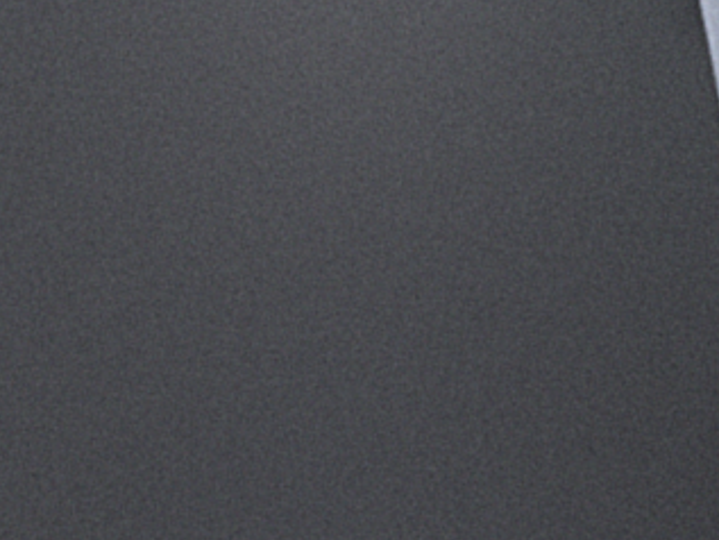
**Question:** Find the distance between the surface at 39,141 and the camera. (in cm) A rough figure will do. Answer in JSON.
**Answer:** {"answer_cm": 107}

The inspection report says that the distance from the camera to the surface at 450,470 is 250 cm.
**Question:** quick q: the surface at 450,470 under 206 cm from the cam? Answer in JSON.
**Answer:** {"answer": false}

